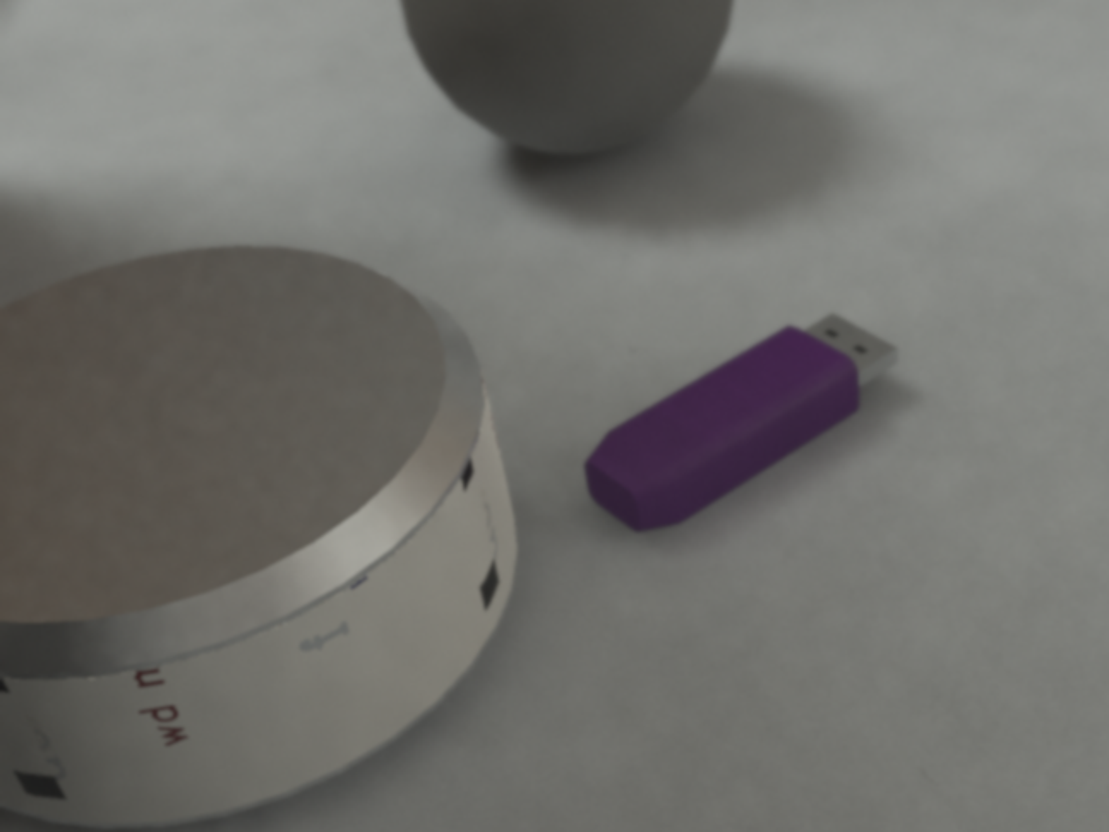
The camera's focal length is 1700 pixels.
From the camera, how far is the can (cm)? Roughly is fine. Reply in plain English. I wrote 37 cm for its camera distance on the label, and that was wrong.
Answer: The can is at a depth of 20 cm.
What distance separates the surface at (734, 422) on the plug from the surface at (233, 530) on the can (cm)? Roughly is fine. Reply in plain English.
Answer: Taking depth into account, the surface at (734, 422) on the plug and the surface at (233, 530) on the can are 8 cm apart.
